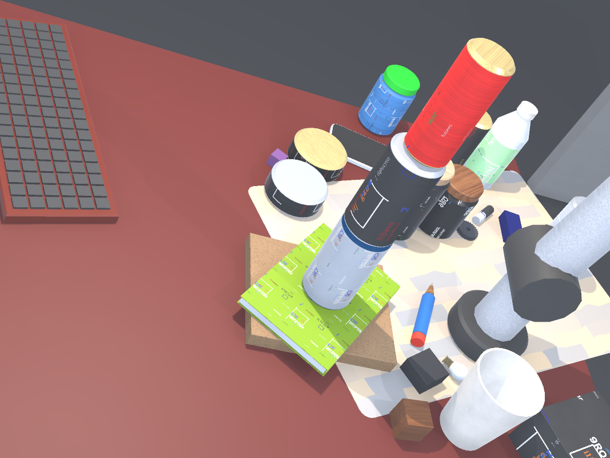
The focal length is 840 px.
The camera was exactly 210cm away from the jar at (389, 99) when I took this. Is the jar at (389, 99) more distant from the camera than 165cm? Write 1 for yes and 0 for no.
1
